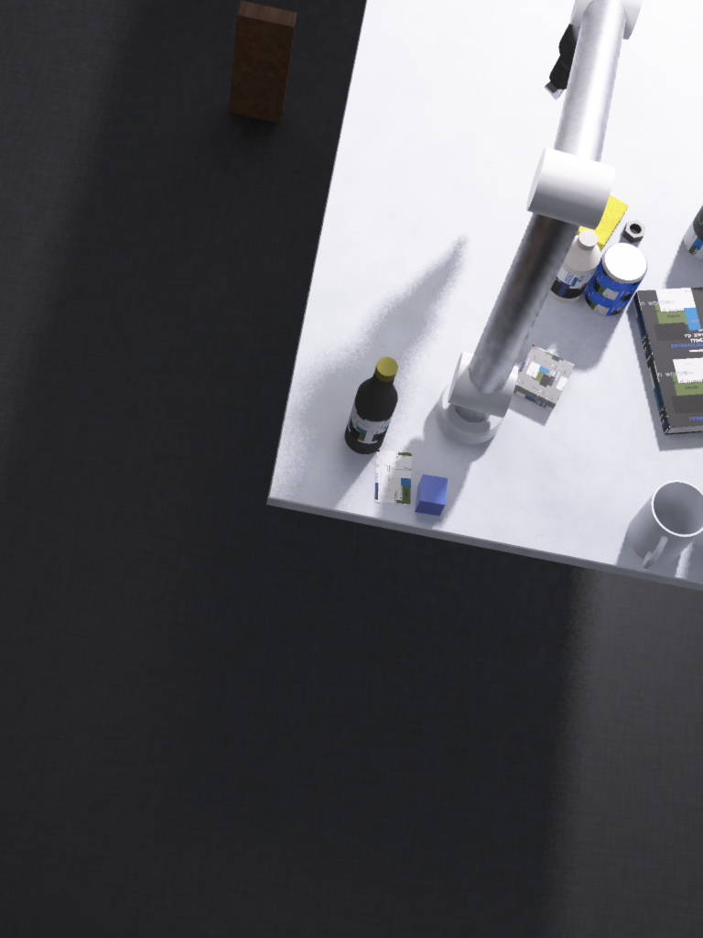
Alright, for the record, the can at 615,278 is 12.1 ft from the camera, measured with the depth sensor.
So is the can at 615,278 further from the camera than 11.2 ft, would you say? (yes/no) Yes.
